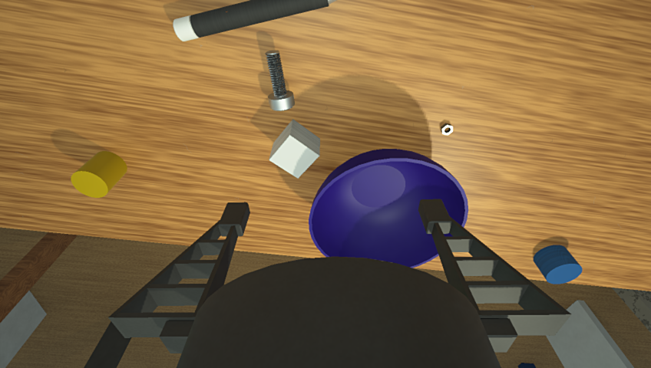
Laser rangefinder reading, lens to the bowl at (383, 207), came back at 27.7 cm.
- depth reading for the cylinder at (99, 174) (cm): 22.6
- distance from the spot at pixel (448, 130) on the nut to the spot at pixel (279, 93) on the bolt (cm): 13
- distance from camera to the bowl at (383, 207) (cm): 27.7
